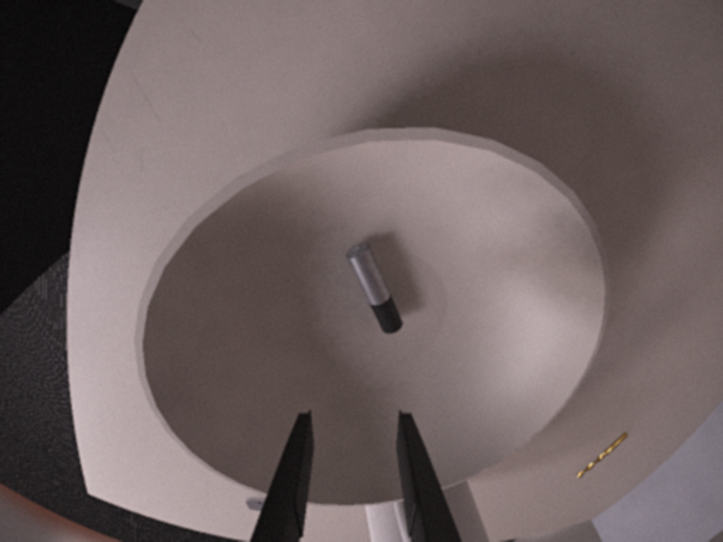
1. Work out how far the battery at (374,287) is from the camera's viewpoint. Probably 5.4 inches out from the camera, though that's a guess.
About 5.7 inches
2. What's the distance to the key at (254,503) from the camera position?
About 9.8 inches
